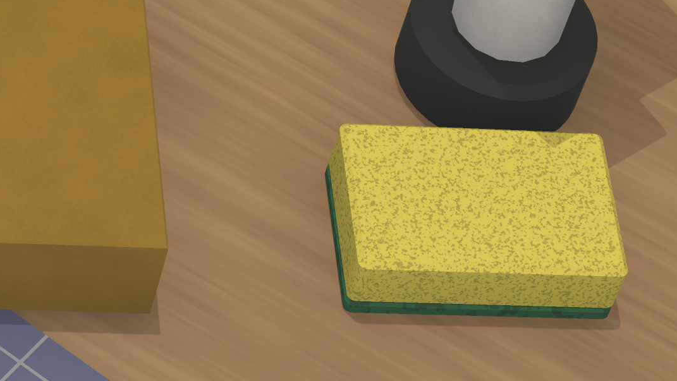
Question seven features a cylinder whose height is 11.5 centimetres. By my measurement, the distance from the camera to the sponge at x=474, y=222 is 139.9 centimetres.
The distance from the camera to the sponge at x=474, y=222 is 139.9 centimetres.
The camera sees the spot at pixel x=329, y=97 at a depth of 146.7 centimetres.
